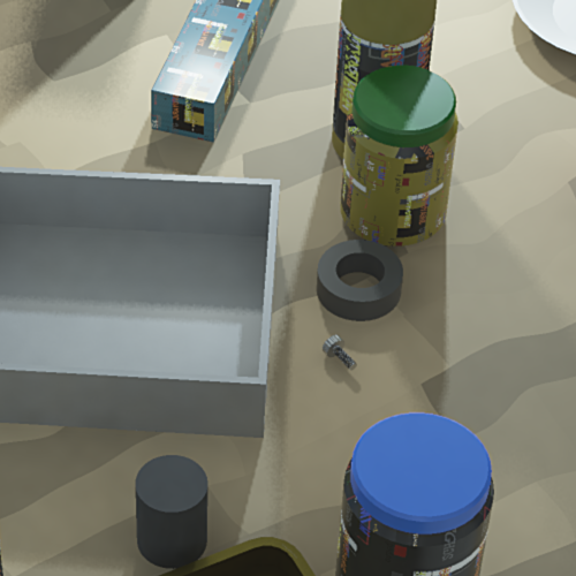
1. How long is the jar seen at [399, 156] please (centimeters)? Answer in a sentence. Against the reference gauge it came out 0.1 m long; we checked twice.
The longest visible dimension of the jar seen at [399, 156] is 10 centimetres.
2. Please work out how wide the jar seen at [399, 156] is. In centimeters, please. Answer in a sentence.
Width-wise, the jar seen at [399, 156] comes in at 6 centimetres.
